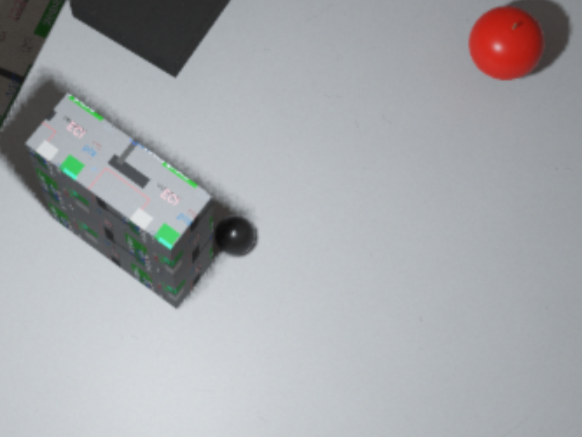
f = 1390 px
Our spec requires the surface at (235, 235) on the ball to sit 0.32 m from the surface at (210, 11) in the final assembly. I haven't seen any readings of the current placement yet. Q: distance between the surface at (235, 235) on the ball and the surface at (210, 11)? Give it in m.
0.24
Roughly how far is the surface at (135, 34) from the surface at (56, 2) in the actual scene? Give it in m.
0.99
